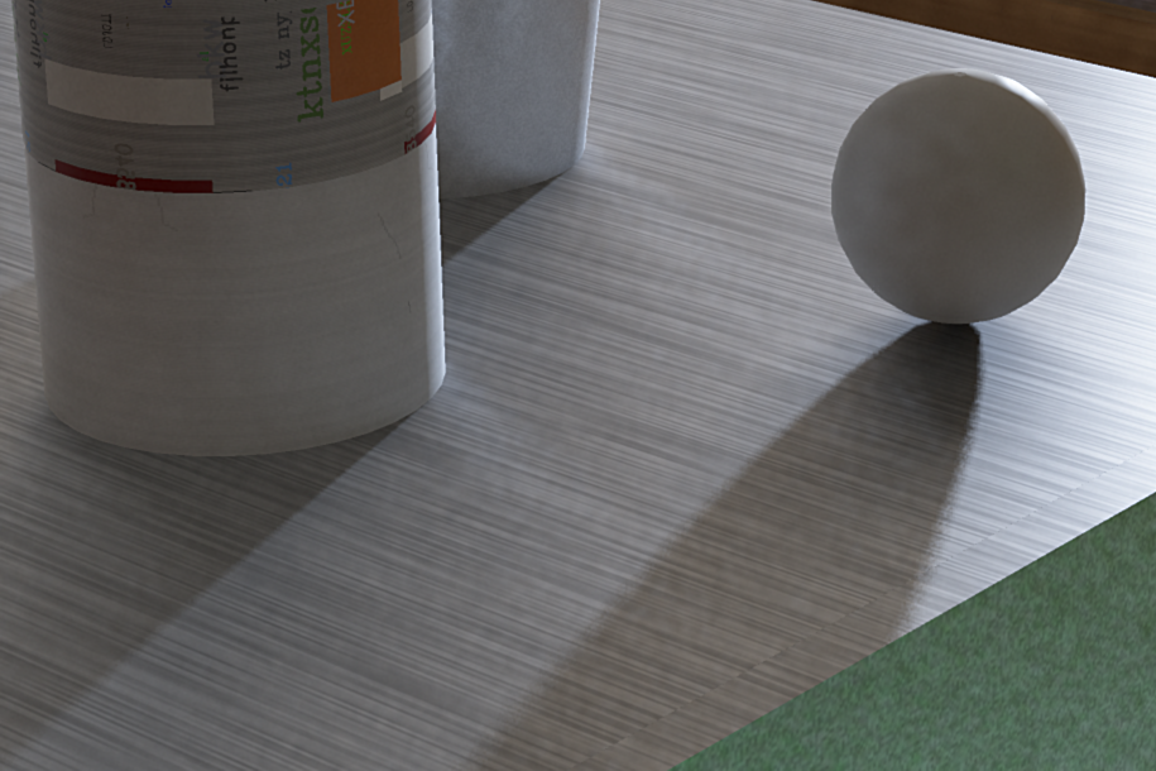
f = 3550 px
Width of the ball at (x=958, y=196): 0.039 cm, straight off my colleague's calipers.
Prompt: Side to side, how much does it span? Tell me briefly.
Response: It looks closer to 0.039 metres, so I'd double-check that 0.039 cm.

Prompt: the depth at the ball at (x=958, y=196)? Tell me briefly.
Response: I'd estimate 0.535 metres.

